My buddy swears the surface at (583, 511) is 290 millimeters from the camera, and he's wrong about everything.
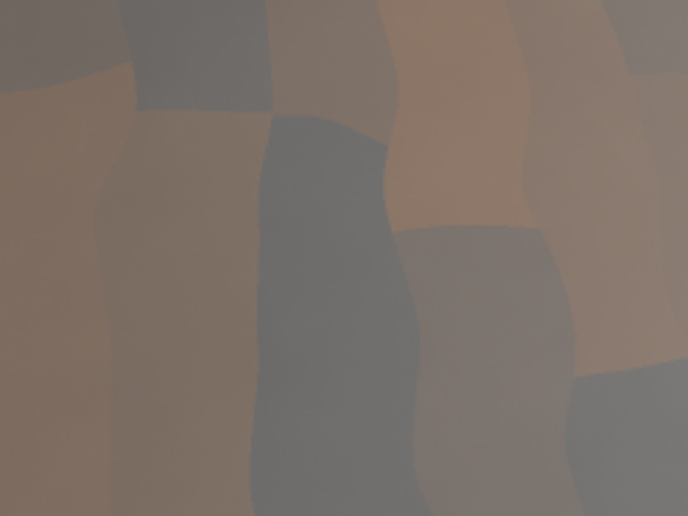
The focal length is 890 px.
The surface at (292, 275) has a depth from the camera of 264 millimeters.
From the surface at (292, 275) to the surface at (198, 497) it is 69 millimeters.
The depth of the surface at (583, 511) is 235 millimeters.
